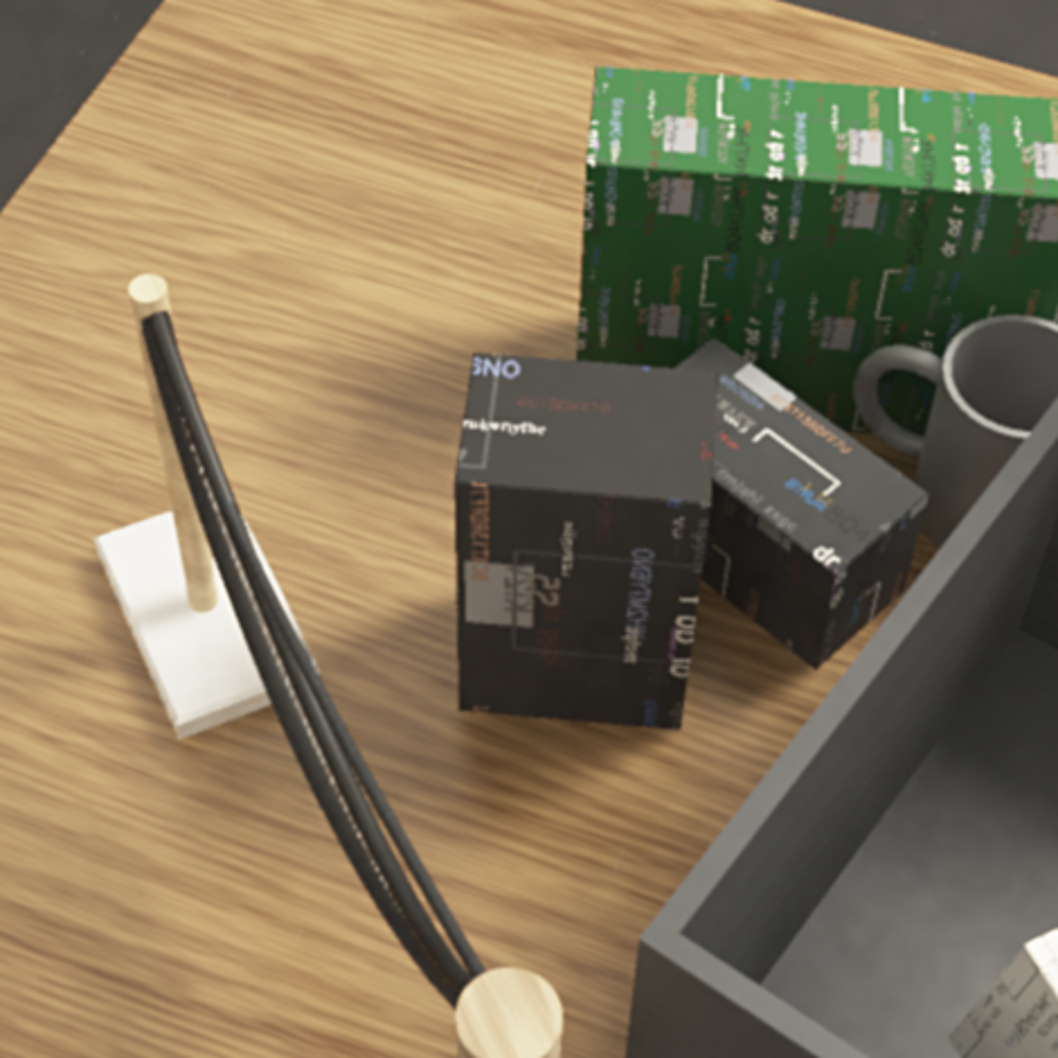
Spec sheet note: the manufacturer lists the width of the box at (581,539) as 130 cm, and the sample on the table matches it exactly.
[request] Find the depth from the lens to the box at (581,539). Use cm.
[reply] The camera is 82.5 cm from the box at (581,539).
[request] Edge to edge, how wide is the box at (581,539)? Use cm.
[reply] It looks closer to 9.3 cm, so I'd double-check that 130 cm.
